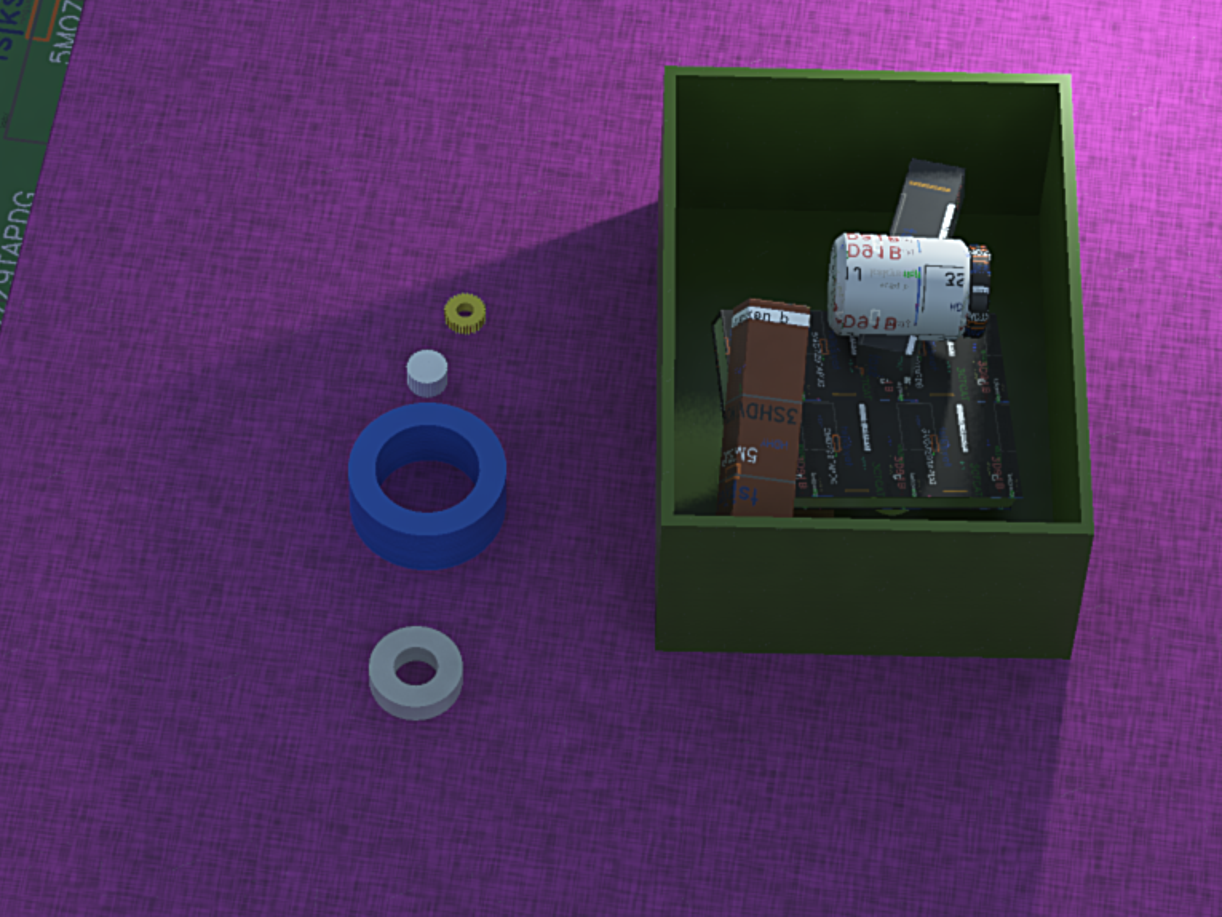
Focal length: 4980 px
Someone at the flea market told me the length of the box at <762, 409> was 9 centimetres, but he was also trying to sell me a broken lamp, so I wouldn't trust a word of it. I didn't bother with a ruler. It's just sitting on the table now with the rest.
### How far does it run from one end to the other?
About 15 centimetres.

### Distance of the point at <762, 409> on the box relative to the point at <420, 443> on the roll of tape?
About 28 centimetres apart.

